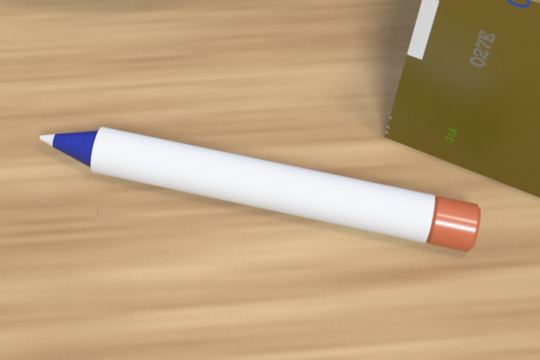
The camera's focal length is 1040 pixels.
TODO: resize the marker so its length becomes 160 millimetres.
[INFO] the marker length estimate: 126 millimetres
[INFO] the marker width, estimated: 13 millimetres
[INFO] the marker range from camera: 289 millimetres
